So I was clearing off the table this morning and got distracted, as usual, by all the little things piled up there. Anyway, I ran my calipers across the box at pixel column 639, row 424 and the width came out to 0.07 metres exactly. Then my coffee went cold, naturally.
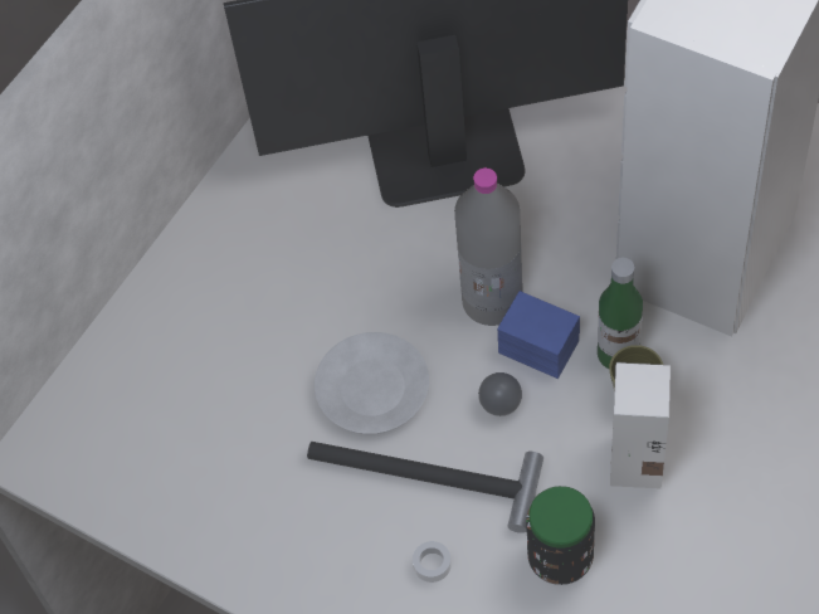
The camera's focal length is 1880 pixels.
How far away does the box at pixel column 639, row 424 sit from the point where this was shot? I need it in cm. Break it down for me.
Actual size ~ 7.0 cm (from the question)
Opposite edges: (612, 424), (666, 427)
Size in the image = sqrt((666 - 612)**2 + (427 - 424)**2) = 54 px
Distance from the camera = focal length * actual size / size in the image = 1880 * 7.0 / 54 = 243.7 cm
